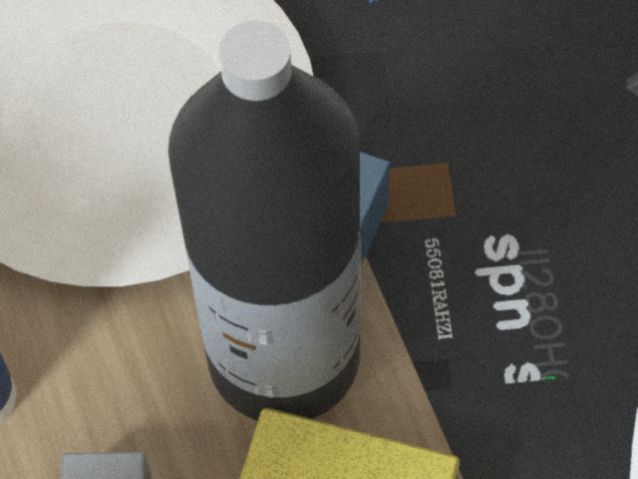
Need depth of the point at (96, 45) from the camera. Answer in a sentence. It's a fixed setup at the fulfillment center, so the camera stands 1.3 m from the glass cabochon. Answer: The point at (96, 45) sits 1.113 m from the camera.
